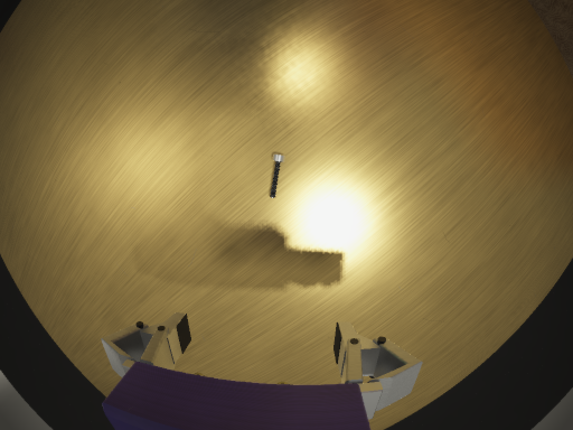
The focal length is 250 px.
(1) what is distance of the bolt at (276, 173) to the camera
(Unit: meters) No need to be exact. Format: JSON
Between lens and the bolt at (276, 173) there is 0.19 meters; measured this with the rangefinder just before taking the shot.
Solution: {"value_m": 0.19}
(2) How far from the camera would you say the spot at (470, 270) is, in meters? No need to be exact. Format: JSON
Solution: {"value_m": 0.21}
